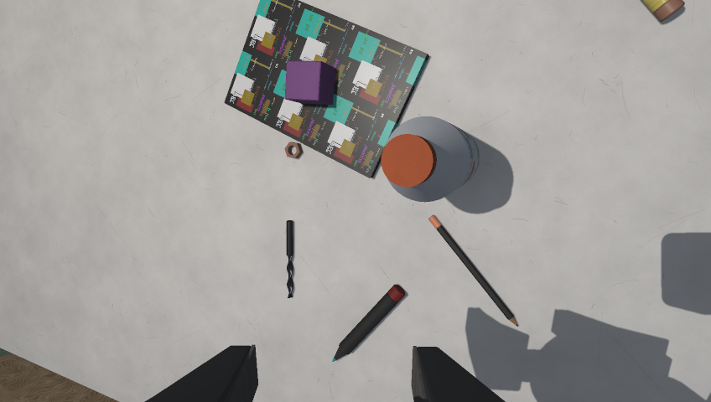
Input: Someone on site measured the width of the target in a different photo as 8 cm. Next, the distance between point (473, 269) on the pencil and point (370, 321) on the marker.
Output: The Euclidean distance from point (473, 269) on the pencil to point (370, 321) on the marker measures 12 cm.
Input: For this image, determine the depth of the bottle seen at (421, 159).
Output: Relative to the camera, the bottle seen at (421, 159) sits at a depth of 24 cm.
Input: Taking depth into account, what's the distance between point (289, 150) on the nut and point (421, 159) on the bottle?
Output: As the crow flies, point (289, 150) on the nut to point (421, 159) on the bottle is 25 cm.
